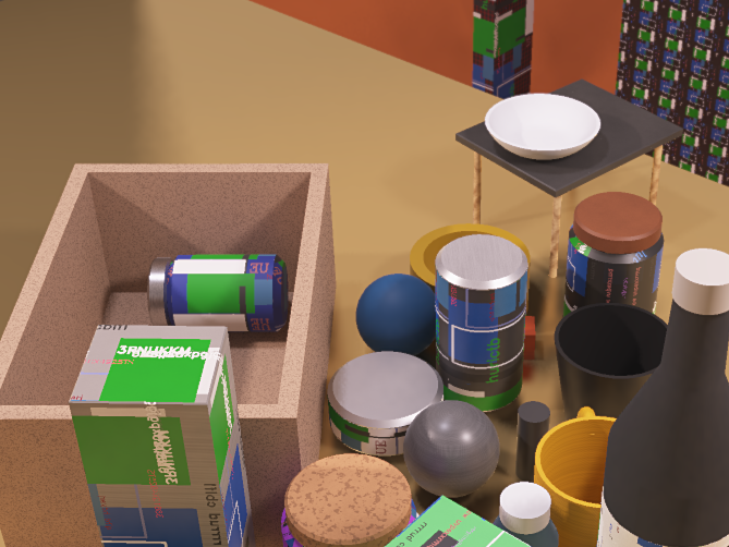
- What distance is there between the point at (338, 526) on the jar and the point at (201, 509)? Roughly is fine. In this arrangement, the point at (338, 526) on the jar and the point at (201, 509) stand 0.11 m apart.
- 0.11 m
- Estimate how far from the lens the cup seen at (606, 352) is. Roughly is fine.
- ~1.29 m
